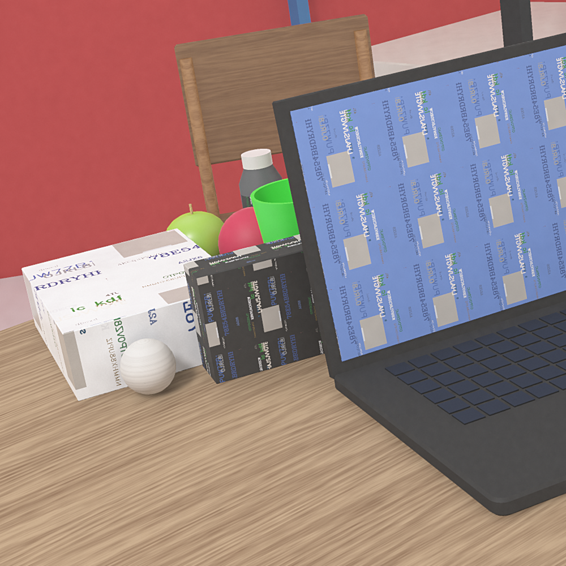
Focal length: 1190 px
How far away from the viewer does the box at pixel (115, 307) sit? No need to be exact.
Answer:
0.94 m
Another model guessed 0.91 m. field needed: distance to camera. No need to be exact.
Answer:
0.94 m
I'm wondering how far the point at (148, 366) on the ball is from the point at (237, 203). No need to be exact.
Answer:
3.11 m
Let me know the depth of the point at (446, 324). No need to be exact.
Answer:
0.89 m
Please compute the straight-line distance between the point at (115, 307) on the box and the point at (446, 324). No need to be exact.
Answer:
0.26 m
